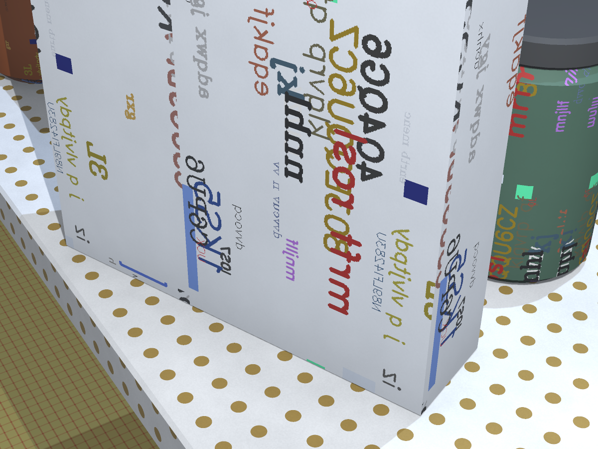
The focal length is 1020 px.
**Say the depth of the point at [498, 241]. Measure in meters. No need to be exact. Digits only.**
0.5

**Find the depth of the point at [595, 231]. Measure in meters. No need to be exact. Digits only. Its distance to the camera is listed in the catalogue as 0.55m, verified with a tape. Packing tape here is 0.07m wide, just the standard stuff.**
0.55

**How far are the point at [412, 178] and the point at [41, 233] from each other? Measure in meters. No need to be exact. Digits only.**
0.25

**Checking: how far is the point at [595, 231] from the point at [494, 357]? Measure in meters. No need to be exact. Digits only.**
0.12

